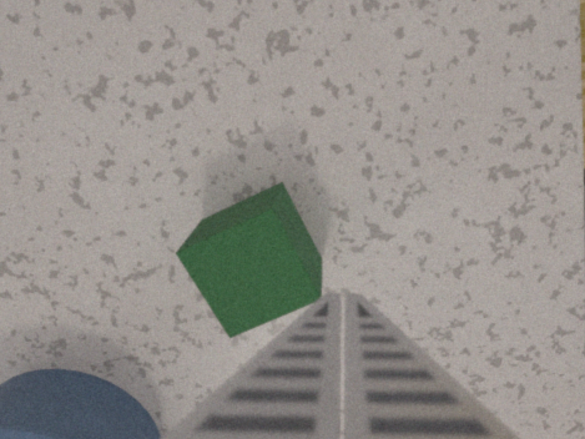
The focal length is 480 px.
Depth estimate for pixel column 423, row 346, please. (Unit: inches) approx. 10.2 inches
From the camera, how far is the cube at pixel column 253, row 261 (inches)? approx. 7.9 inches
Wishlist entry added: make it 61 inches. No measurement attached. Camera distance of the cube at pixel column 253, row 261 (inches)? approx. 7.9 inches
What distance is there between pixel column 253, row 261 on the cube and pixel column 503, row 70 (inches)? approx. 5.5 inches
